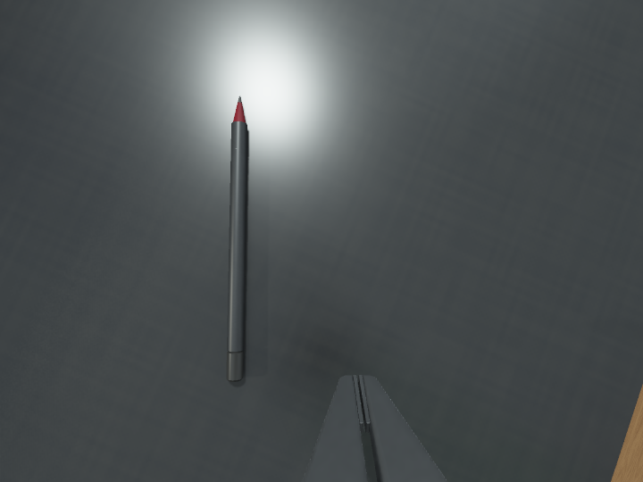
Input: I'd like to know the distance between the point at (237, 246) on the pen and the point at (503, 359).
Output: Approximately 15.1 cm
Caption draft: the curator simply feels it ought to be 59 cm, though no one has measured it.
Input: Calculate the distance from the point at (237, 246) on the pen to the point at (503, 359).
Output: Approximately 15.1 cm
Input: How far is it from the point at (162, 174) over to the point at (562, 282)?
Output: Approximately 22.3 cm
